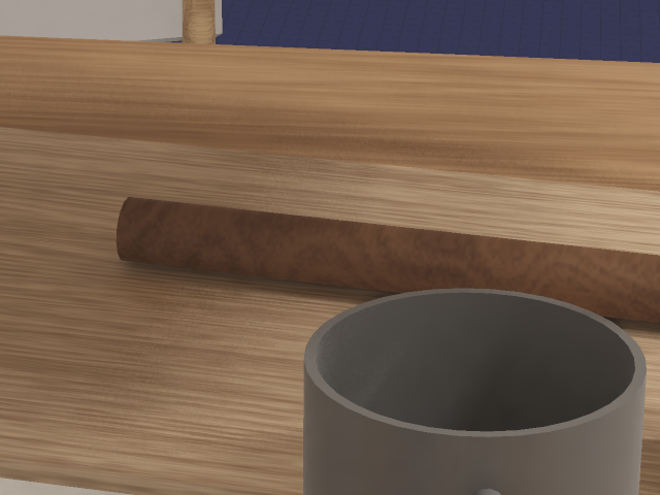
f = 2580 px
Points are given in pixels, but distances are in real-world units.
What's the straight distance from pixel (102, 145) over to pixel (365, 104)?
0.136 m
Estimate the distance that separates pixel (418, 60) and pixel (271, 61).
0.07 m
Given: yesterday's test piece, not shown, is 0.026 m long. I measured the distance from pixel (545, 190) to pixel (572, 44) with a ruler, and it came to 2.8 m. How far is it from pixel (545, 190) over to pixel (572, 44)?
2.8 m
